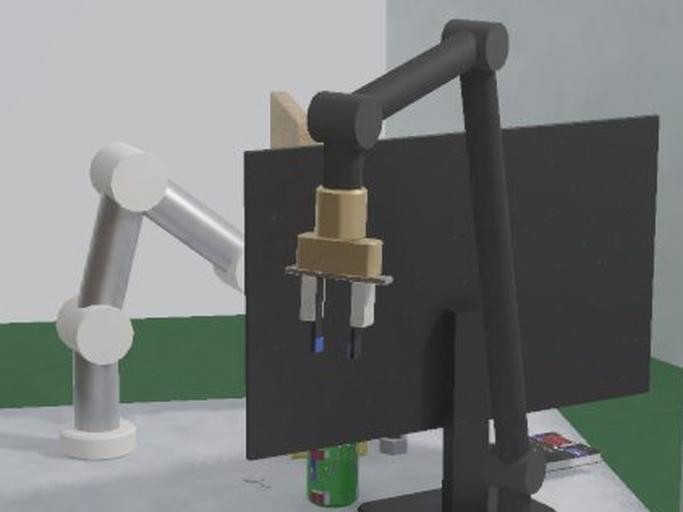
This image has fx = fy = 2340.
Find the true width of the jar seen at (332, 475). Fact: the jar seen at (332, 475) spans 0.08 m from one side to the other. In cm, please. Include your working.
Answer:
Real size = 8.0 cm (from the question)
Answer: 8.0 cm
